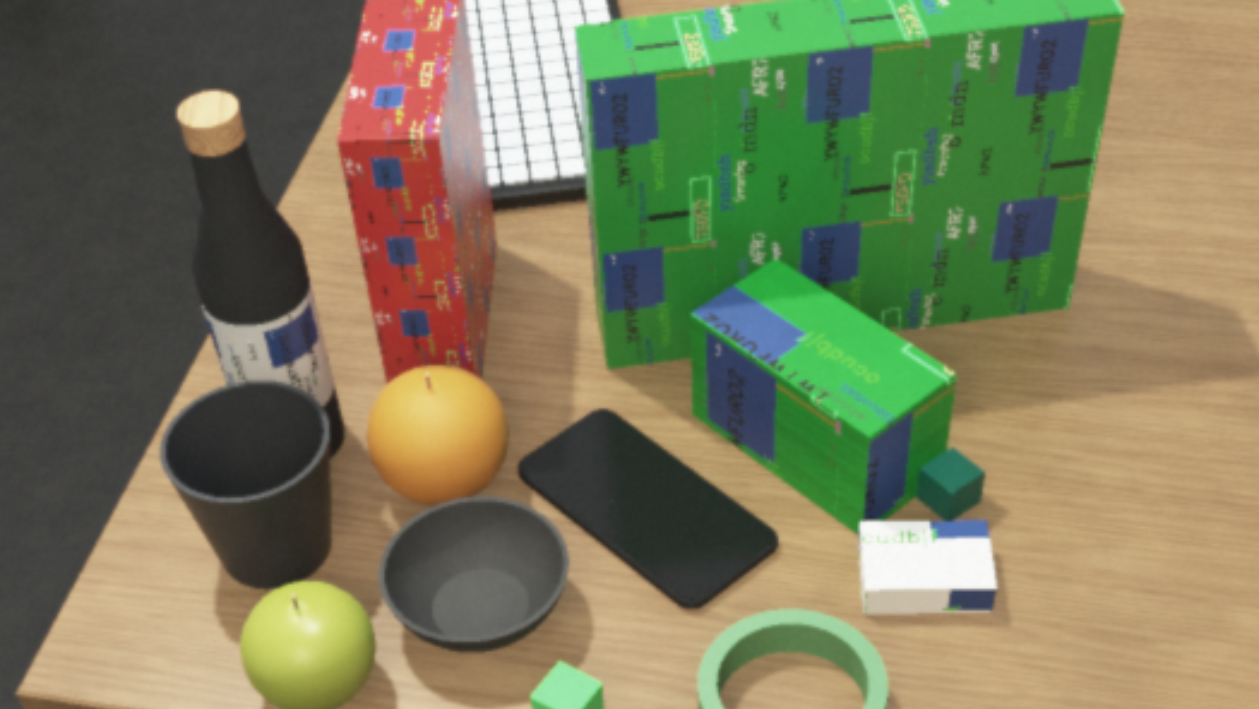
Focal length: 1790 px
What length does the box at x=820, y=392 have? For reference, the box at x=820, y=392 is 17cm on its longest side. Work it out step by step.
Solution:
Actual size ≈ 17.0 cm, as given
Answer: 17.0 cm
